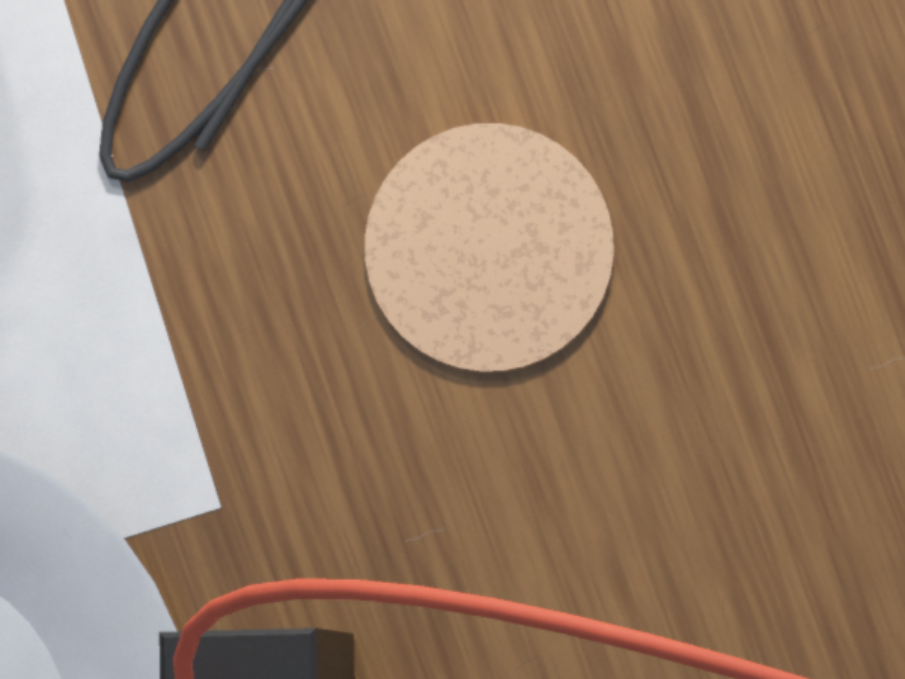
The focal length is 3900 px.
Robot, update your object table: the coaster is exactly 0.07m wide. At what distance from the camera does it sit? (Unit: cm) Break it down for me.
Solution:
Physical size = 7.0 cm (your figure)
Edges: (365, 247), (612, 247)
Apparent size = 612 − 365 = 247 px
Depth = focal length × physical size ÷ apparent size = 3900 × 7.0 ÷ 247 = 110.5 cm
